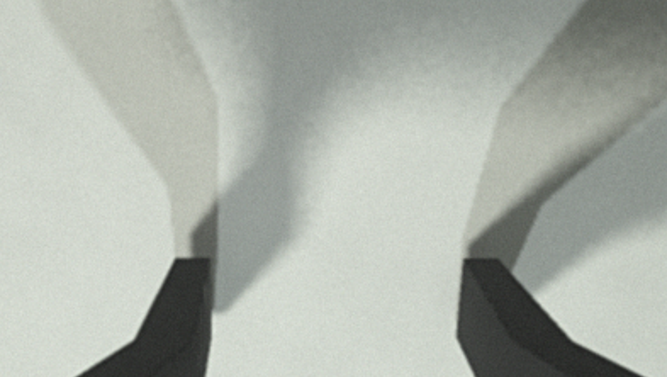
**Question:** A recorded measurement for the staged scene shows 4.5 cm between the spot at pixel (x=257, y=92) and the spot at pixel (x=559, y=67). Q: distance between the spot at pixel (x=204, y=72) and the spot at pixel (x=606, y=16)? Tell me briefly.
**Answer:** It comes to 5.9 cm.

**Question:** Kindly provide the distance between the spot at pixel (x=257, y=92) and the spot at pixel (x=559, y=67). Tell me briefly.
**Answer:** The answer is 4.5 cm.

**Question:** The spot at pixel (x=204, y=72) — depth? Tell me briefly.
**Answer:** Depth: 9.5 cm.

